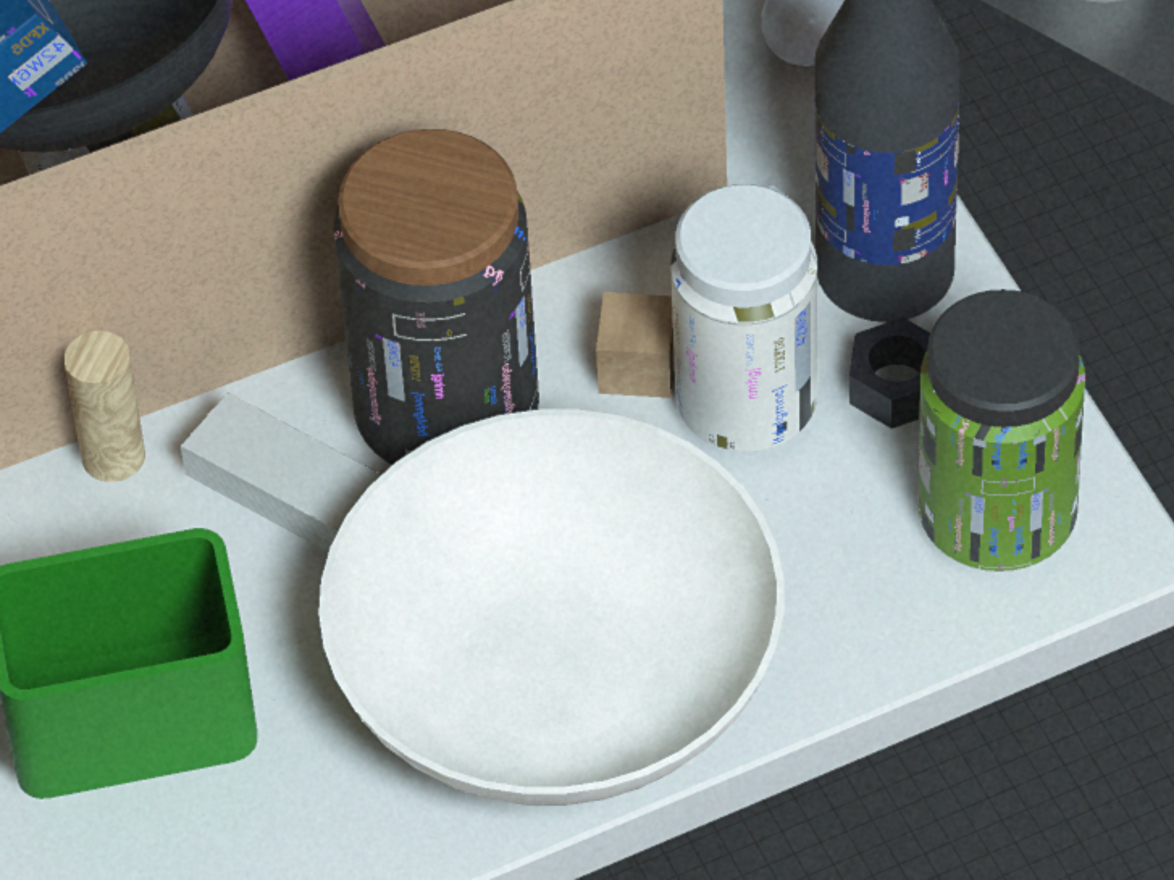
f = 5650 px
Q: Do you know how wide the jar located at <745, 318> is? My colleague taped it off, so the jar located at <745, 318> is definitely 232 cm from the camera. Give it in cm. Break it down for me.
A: Depth ≈ 232.0 cm (as stated)
Edge pixels: (672, 317), (816, 317)
Size in pixels = 816 − 672 = 144 px
Actual size = depth × size in pixels / focal length = 232.0 × 144 / 5650 = 5.9 cm
